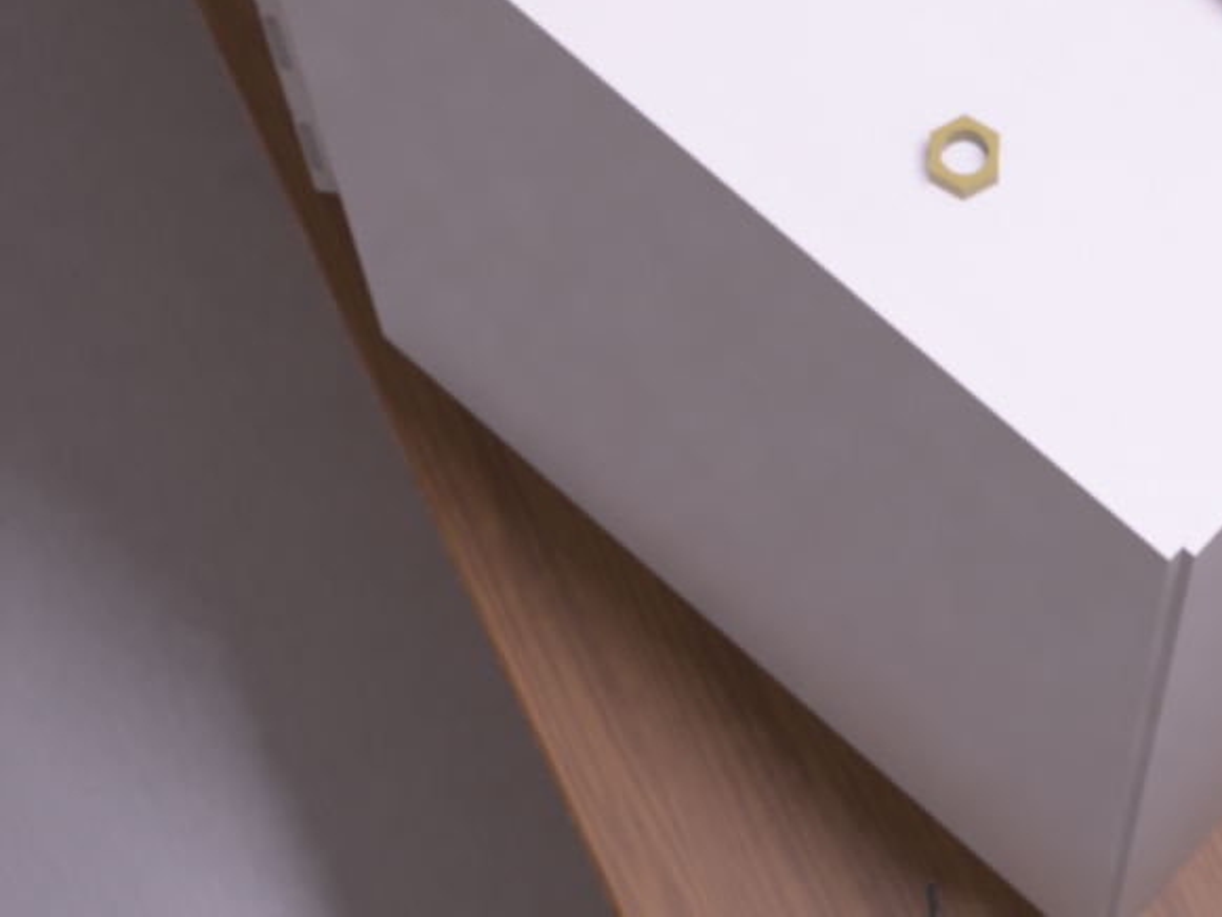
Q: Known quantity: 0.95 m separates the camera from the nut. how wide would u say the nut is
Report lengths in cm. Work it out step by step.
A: Depth = 95.0 cm (from the question)
Endpoints: (930, 157), (998, 157)
Size in pixels = 998 − 930 = 68 px
Focal length ≈ 4790 px
Physical size = depth × size in pixels ÷ focal length = 95.0 × 68 ÷ 4790 = 1.3 cm
